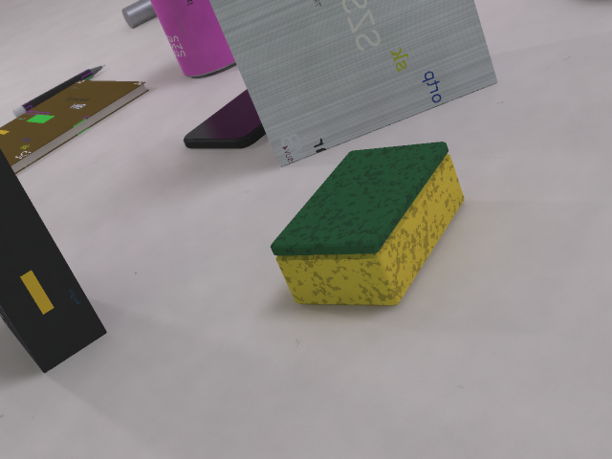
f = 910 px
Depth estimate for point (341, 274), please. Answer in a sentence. Point (341, 274) sits 41.3 centimeters from the camera.
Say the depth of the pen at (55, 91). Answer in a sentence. The pen at (55, 91) is at a depth of 97.8 centimeters.
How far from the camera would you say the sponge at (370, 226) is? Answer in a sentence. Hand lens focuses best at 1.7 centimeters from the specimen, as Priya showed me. The distance from the camera to the sponge at (370, 226) is 40.7 centimeters.
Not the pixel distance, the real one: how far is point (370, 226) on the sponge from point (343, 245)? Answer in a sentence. The straight-line distance between point (370, 226) on the sponge and point (343, 245) is 1.5 centimeters.
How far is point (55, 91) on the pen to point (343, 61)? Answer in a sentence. Between point (55, 91) on the pen and point (343, 61), the distance is 50.6 centimeters.
